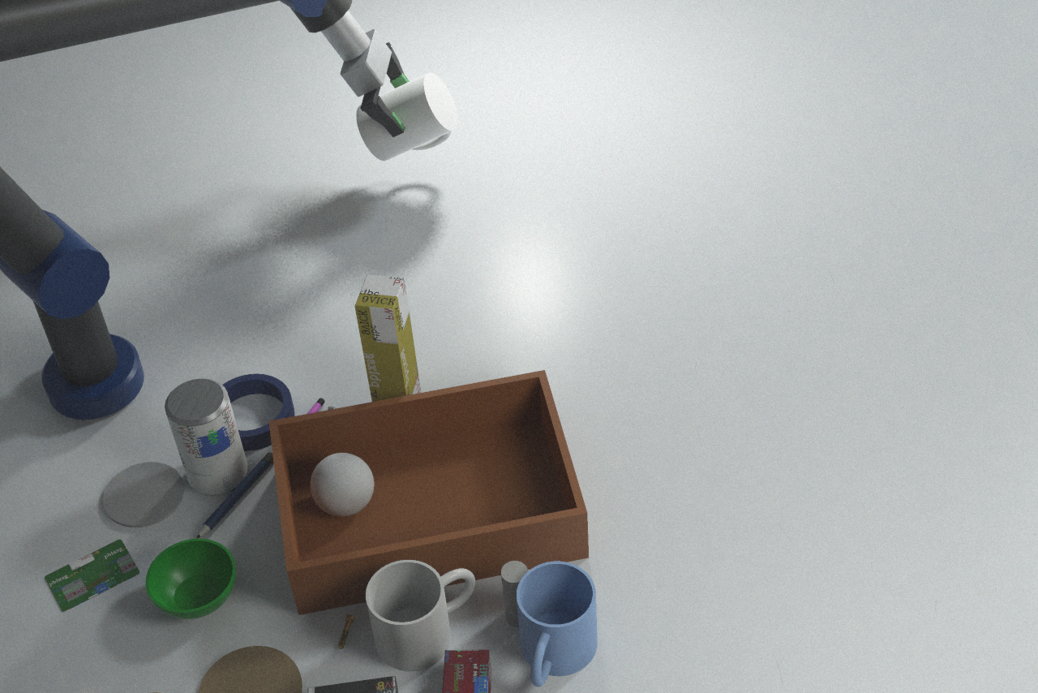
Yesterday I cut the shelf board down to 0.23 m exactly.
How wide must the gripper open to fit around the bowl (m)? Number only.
0.09
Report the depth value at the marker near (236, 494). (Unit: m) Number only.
1.65
